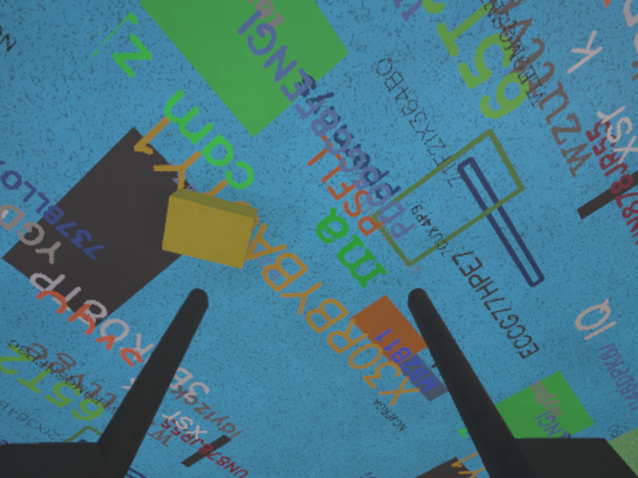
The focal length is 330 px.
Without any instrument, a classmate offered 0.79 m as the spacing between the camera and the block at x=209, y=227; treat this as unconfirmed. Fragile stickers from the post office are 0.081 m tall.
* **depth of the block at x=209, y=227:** 0.15 m
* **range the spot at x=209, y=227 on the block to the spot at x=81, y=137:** 0.07 m
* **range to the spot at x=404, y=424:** 0.22 m
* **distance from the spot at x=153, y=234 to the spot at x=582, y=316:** 0.24 m
